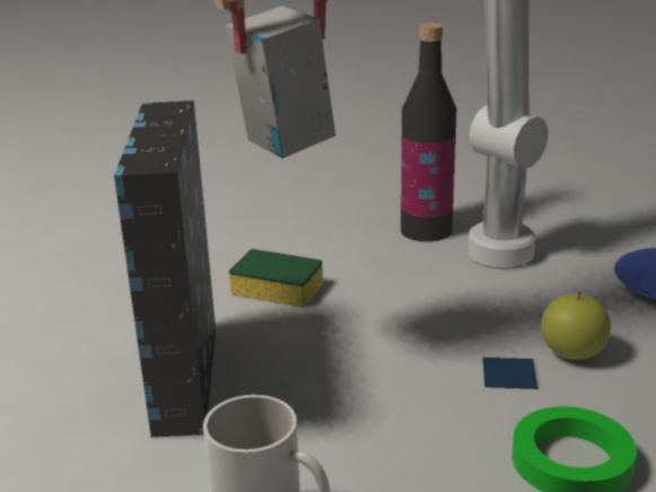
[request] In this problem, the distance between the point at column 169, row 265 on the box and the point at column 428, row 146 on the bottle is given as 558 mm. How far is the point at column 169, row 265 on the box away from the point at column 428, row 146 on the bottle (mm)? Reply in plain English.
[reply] From what you told me, 558 mm.
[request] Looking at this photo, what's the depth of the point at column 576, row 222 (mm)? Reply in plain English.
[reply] Depth: 1494 mm.
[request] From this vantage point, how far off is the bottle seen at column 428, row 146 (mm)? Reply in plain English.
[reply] It's 1379 mm away.
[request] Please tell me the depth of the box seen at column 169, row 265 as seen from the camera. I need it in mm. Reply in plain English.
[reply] 940 mm.
